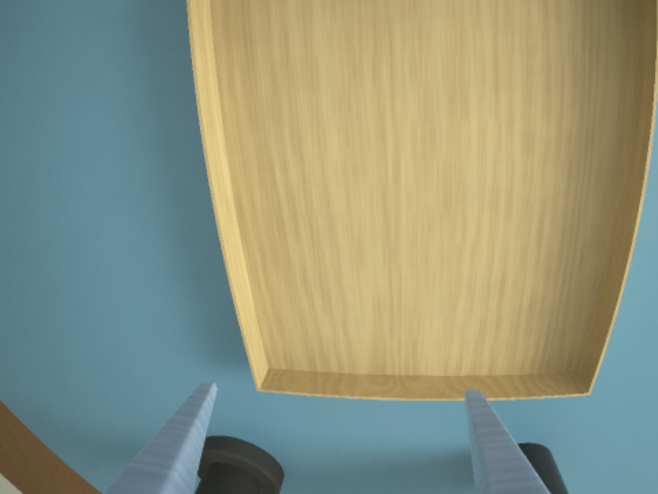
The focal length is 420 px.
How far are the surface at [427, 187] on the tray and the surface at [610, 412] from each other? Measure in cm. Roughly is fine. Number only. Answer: 24
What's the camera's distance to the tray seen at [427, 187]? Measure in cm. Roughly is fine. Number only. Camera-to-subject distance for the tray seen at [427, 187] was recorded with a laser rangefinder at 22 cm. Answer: 22
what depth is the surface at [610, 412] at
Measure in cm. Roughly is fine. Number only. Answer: 27
